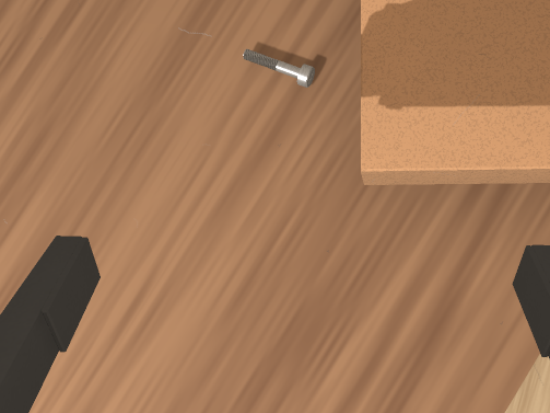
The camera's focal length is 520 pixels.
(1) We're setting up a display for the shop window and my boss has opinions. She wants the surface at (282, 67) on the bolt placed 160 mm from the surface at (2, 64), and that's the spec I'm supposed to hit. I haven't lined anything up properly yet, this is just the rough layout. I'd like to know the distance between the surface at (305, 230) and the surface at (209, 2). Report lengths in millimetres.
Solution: 119 millimeters.
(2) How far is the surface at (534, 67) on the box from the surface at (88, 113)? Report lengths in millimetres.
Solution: 200 millimeters.
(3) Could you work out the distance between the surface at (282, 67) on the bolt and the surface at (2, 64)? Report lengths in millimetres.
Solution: 143 millimeters.
